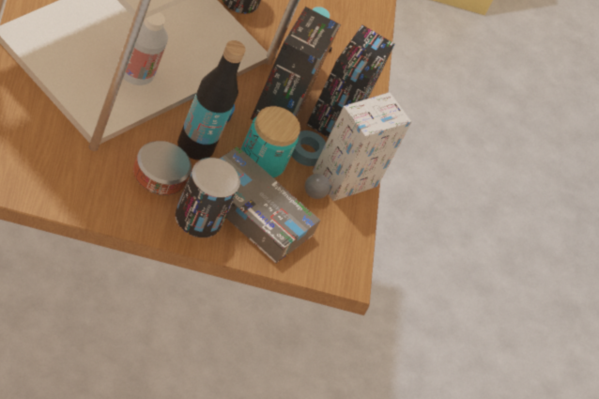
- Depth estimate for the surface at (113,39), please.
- approximately 11 feet
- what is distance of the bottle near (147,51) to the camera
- approximately 10.6 feet
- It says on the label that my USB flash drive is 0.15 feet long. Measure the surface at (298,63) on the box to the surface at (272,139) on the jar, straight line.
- approximately 0.4 feet
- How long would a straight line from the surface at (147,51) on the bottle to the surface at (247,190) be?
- approximately 0.9 feet
